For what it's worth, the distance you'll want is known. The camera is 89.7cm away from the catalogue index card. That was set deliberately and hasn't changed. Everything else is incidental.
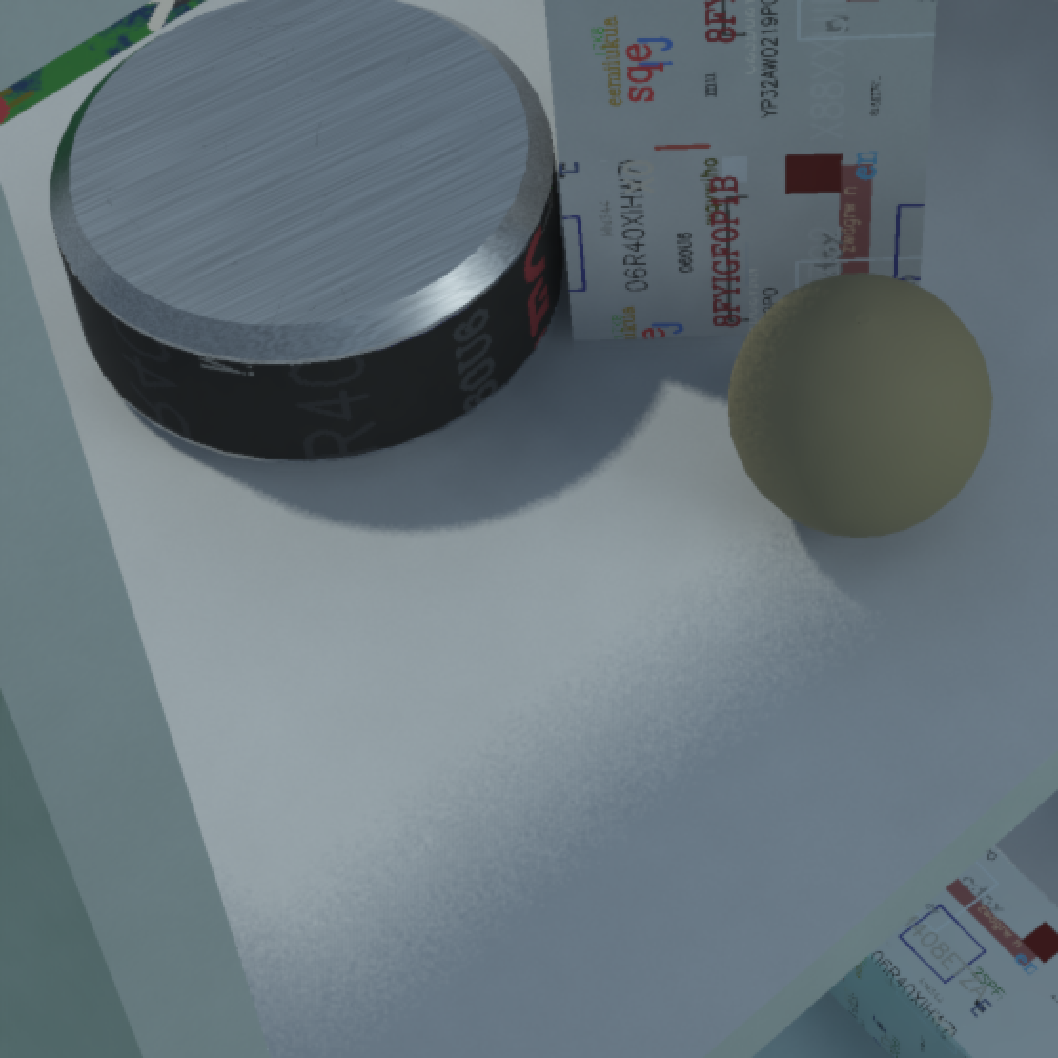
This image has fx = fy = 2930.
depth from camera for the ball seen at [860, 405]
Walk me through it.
Physical size ≈ 4.1 cm
Edge pixels: (729, 405), (990, 405)
Apparent size = 990 − 729 = 261 px
Depth = focal length × physical size ÷ apparent size = 2930 × 4.1 ÷ 261 = 46.0 cm
